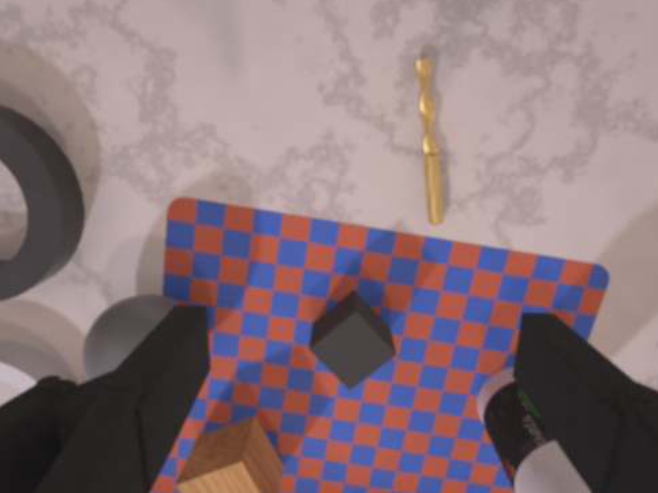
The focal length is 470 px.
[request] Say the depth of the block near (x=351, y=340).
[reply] 10.4 inches
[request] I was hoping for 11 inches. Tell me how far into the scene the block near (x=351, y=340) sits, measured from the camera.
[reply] 10.4 inches
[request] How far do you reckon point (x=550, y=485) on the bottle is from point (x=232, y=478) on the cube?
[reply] 6.9 inches
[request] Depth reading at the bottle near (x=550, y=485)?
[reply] 8.7 inches
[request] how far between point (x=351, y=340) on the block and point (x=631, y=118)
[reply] 7.7 inches
